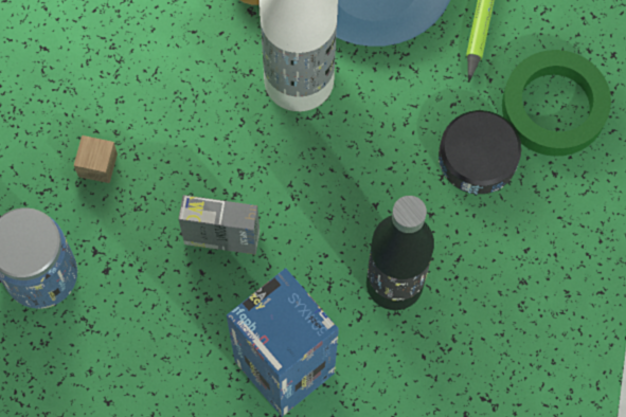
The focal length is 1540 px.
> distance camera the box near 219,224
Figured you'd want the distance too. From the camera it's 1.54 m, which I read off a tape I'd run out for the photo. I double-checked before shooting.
1.54 m.
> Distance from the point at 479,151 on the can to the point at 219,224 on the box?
0.29 m.
